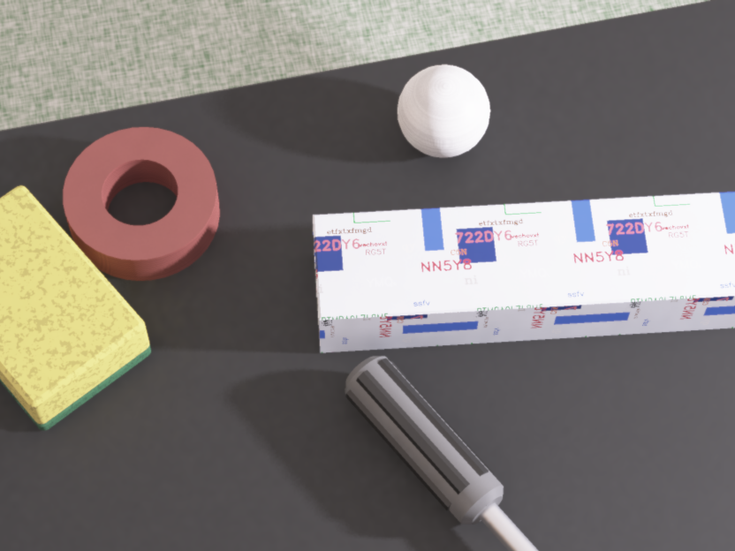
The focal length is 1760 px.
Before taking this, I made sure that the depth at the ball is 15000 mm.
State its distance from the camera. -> I think there's been a mix-up: it looks like 742 mm, not 15000 mm.
